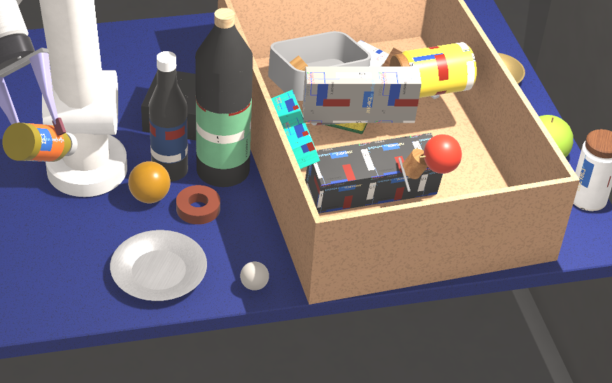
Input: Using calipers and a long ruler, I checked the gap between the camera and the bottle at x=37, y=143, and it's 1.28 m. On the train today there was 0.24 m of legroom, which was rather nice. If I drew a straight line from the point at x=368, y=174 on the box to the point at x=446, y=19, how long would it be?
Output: About 0.36 m
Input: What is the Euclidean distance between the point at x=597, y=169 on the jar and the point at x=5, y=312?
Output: About 0.82 m
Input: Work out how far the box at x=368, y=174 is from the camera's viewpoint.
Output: About 1.71 m
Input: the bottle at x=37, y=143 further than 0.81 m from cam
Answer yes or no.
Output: Yes
